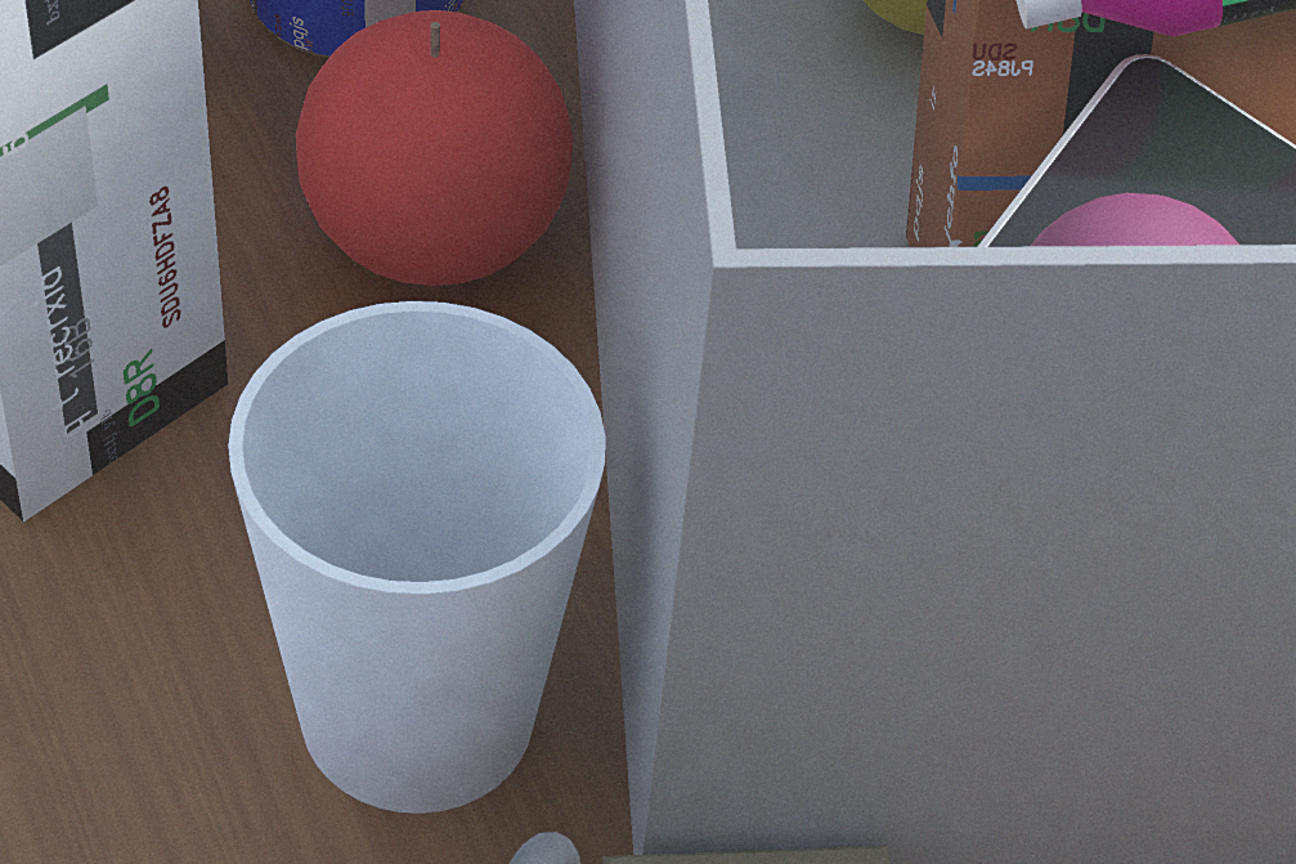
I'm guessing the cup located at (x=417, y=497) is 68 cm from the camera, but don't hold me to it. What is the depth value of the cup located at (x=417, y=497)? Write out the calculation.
Actual size: about 7.6 cm
Edges: (265, 596), (593, 507)
Size in the image = sqrt((593 - 265)^2 + (596 - 507)^2) = 340 px
Focal length: about 2830 px
Distance = focal length * actual size / size in the image = 2830 * 7.6 / 340 = 63.3 cm
